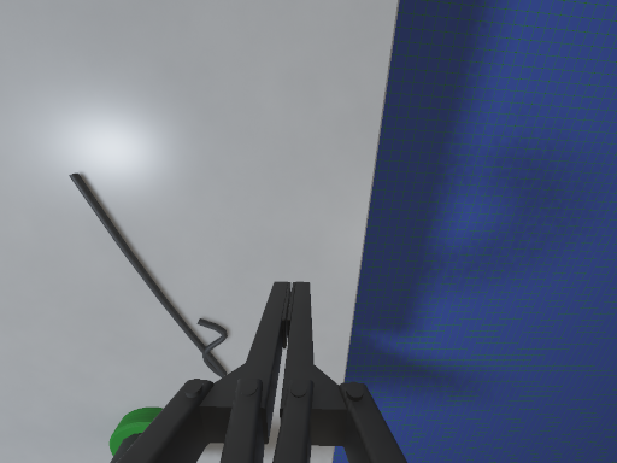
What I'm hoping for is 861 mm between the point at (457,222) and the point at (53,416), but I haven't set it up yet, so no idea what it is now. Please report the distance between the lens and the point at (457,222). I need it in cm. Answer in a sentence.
I'd estimate 89.3 cm.
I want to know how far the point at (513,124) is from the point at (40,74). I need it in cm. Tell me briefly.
107.1 cm or so.
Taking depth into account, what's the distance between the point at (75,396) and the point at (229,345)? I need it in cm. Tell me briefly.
Roughly 19.4 cm.
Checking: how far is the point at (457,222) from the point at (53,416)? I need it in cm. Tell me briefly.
~106 cm
